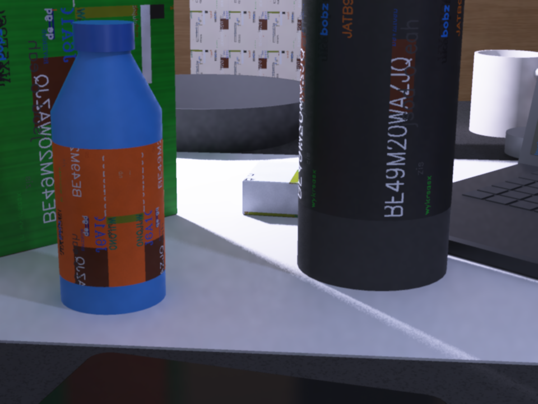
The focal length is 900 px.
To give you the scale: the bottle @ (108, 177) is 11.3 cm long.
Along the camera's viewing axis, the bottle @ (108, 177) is 33.7 cm out.
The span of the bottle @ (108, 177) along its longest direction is 11.3 cm.
